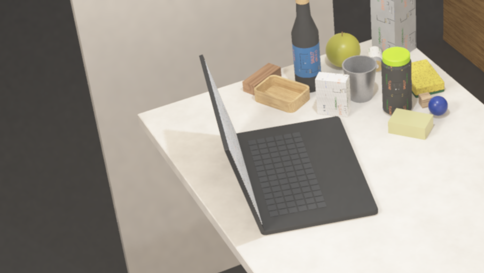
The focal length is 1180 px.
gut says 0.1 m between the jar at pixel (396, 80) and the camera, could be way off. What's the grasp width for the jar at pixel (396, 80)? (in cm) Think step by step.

Depth ≈ 248.9 cm
Opposite edges: (382, 81), (411, 80)
Apparent size = sqrt((411 - 382)^2 + (81 - 80)^2) = 29 px
Real size = depth * apparent size / focal length = 248.9 * 29 / 1180 = 6.1 cm
